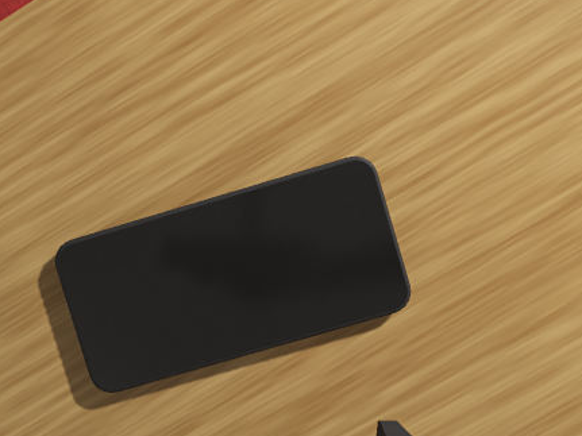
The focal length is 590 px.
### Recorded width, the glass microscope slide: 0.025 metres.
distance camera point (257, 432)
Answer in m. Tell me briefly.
Maybe 0.276 m.

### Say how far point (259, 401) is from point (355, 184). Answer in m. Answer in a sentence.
They're about 0.11 m apart.

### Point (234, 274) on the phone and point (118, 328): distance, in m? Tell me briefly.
Around 0.058 m, point to point.

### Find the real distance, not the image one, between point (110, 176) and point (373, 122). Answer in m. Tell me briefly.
Roughly 0.123 m in a straight line.

